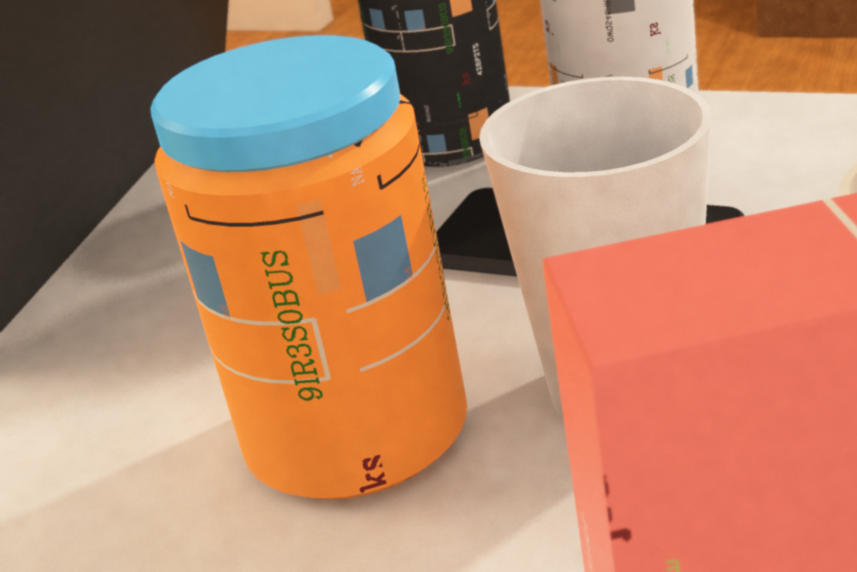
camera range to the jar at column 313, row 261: 39 cm
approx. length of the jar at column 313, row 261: 16 cm
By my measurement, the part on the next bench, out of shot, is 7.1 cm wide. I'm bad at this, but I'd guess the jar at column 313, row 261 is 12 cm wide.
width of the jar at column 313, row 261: 8 cm
